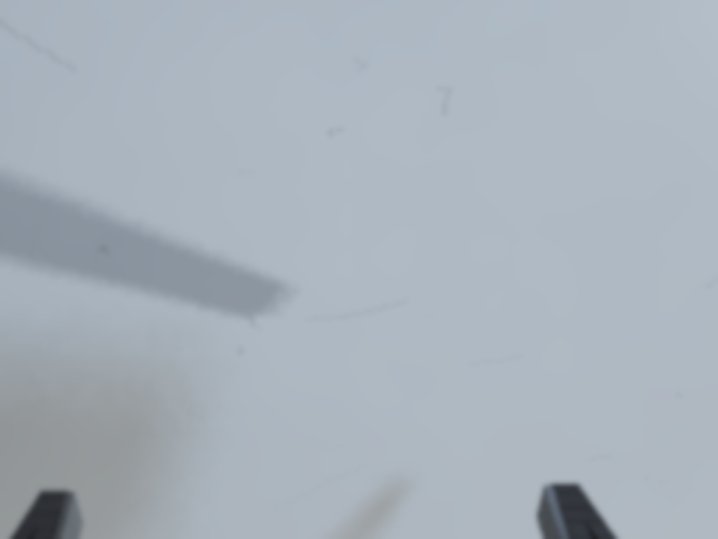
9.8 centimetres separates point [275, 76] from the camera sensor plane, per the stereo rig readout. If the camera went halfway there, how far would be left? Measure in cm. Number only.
4.9
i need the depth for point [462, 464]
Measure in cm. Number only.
20.2
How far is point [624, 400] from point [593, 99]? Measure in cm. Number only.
9.8
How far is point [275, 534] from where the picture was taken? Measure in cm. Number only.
22
